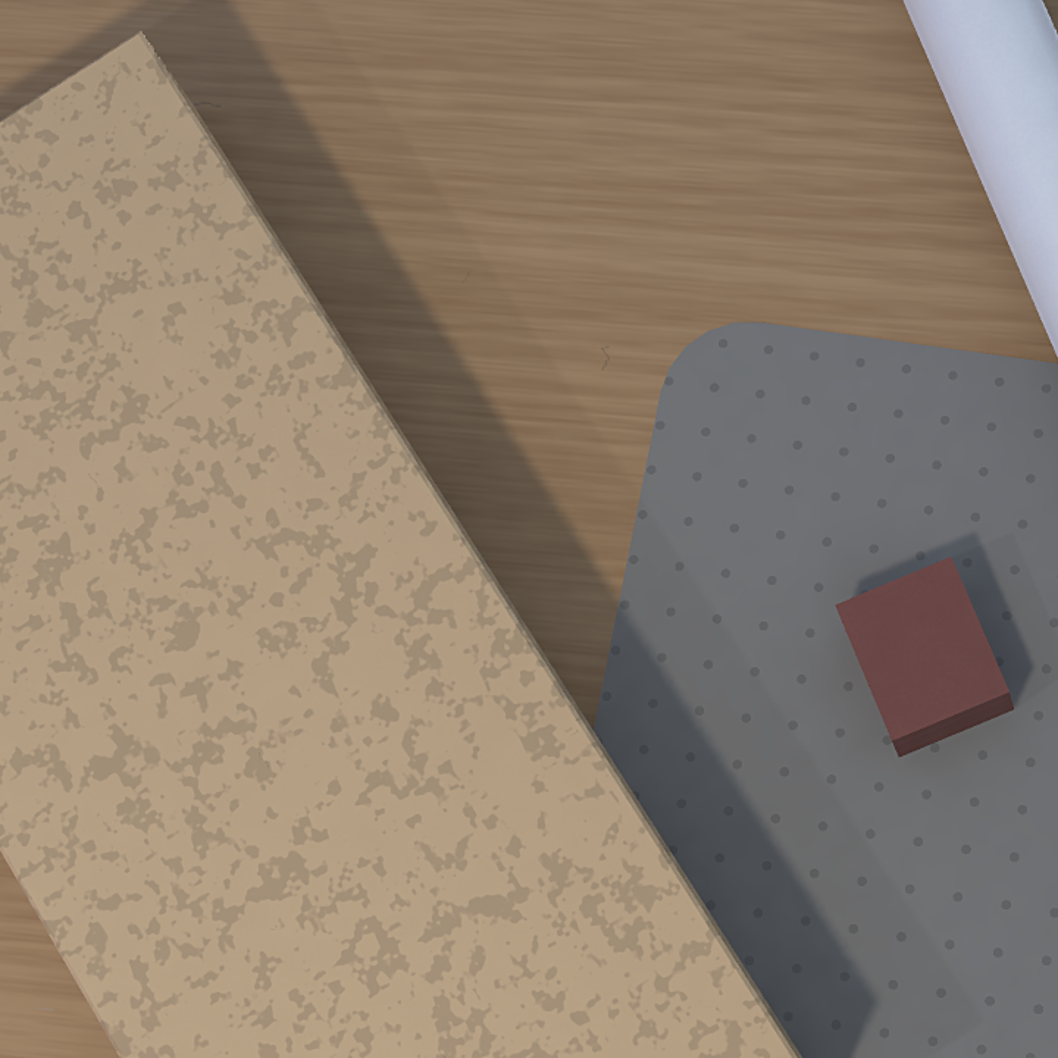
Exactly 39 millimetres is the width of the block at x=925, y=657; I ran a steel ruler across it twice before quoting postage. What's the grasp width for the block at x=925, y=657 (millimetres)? 39 millimetres
